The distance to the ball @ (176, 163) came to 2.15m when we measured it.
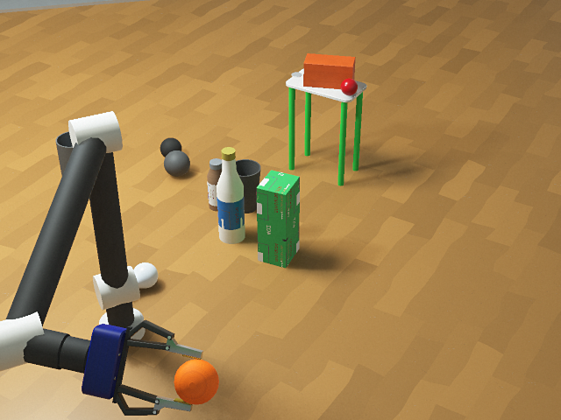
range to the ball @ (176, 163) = 2.15m.
